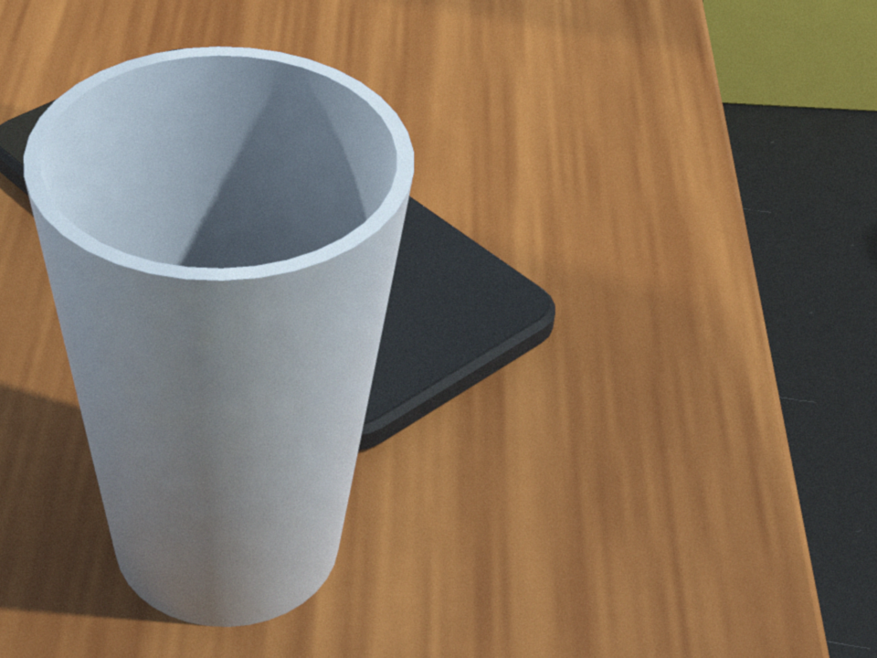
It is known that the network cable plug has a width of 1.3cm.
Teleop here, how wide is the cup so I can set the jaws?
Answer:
Approximately 6cm.
